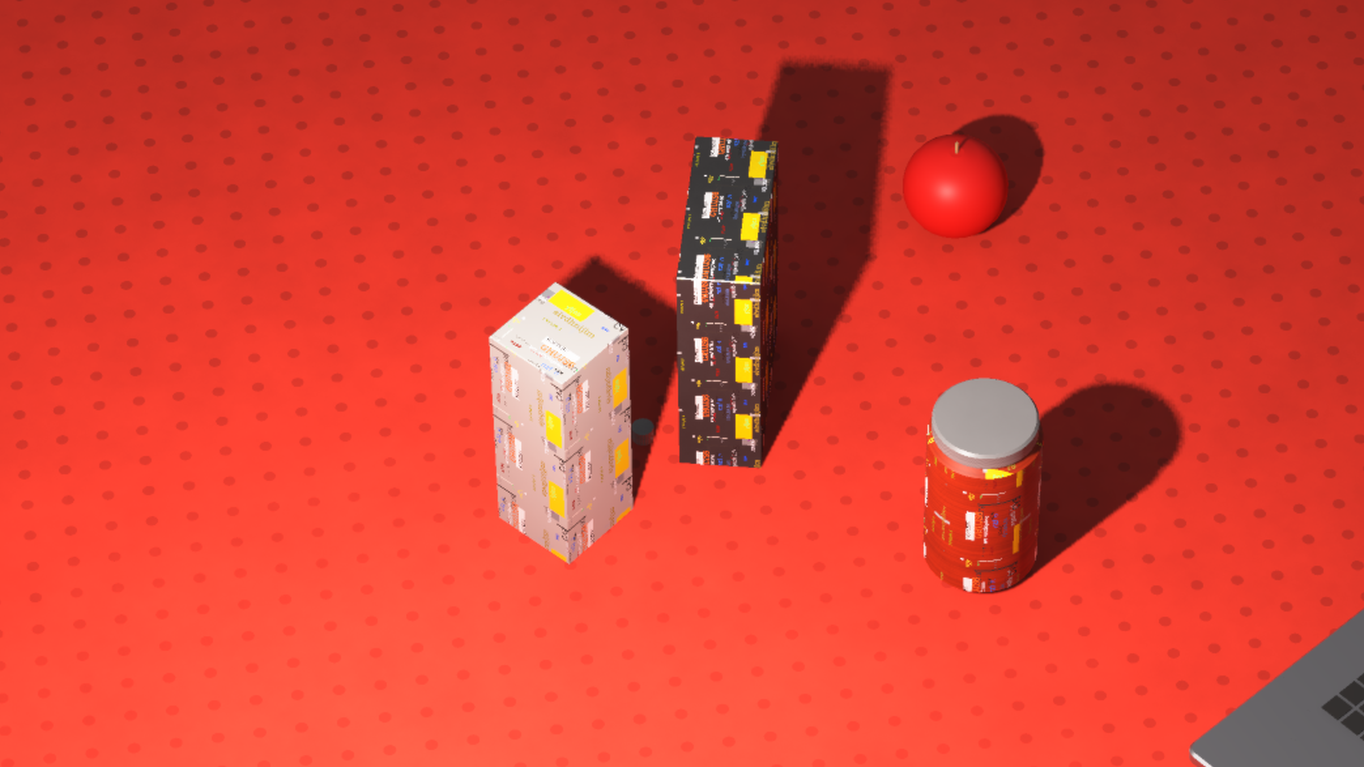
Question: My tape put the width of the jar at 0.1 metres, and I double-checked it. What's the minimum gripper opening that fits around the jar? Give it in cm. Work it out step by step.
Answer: Physical span ≈ 10.0 cm (from the question)
Answer: 10.0 cm
